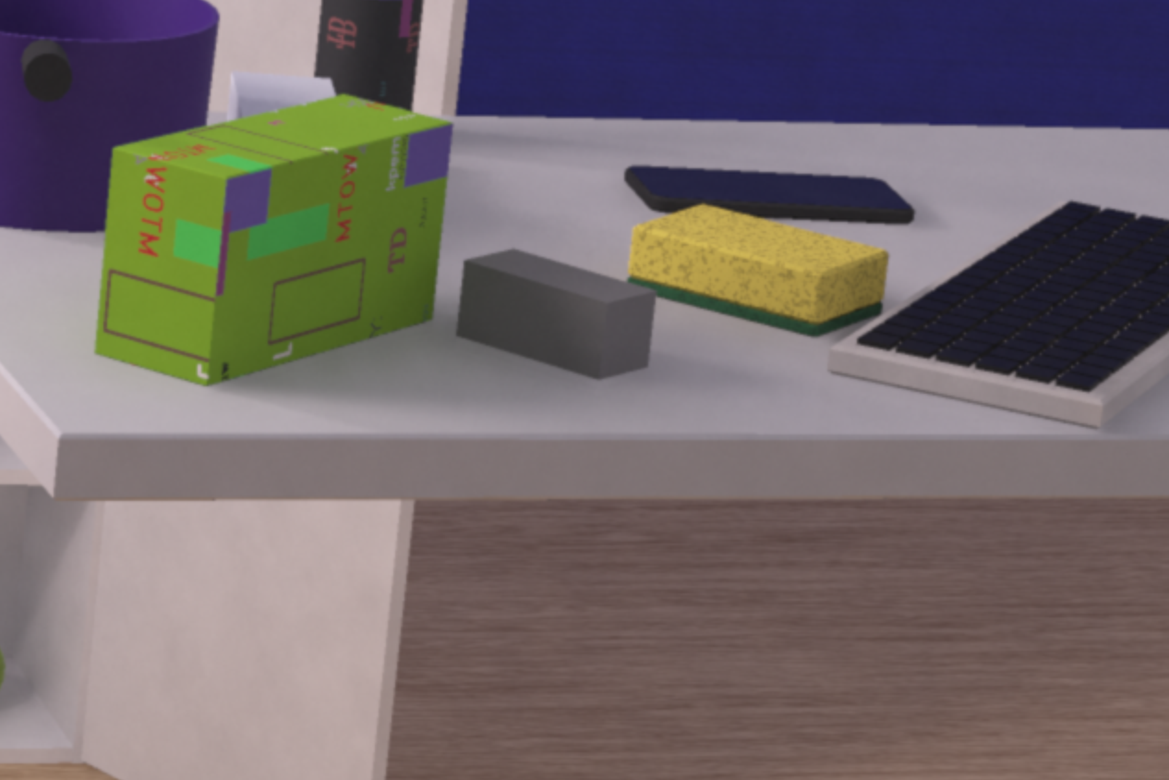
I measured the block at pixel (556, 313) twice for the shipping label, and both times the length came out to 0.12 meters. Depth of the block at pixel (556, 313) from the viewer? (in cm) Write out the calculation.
True size = 12.0 cm (given)
Endpoints: (462, 286), (648, 341)
Size in the image = √((648 − 462)² + (341 − 286)²) = 194 px
Focal length ≈ 5640 px
Depth = focal length × true size ÷ size in the image = 5640 × 12.0 ÷ 194 = 348.9 cm
